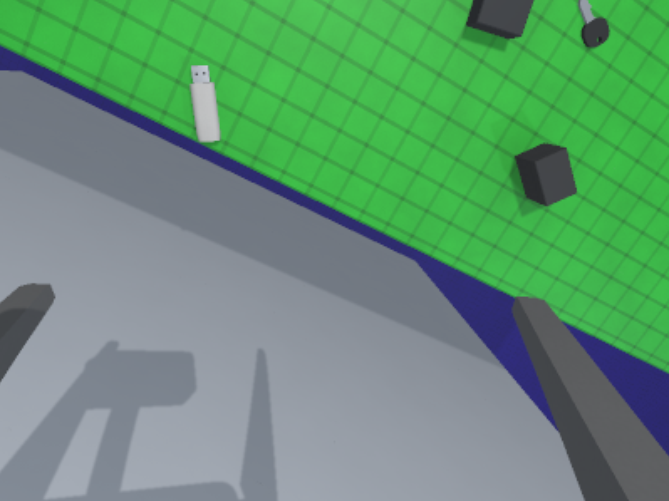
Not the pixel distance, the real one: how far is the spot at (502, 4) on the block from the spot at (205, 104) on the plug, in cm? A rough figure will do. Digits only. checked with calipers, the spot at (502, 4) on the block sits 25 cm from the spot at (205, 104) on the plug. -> 25
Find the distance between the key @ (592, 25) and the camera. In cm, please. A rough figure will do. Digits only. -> 40
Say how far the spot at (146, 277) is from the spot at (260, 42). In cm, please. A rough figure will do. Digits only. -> 34
